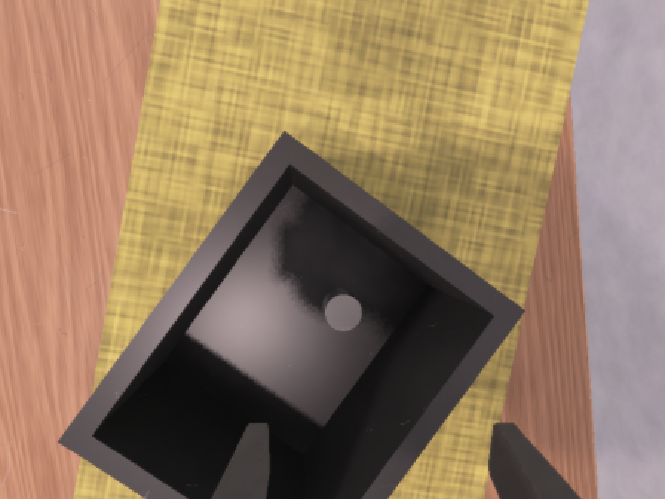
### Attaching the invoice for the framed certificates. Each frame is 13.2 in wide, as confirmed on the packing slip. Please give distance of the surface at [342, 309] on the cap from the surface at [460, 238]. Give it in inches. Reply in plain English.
The Euclidean distance from the surface at [342, 309] on the cap to the surface at [460, 238] measures 3 in.

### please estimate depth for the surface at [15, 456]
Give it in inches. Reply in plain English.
The distance from the camera to the surface at [15, 456] is 9.6 in.

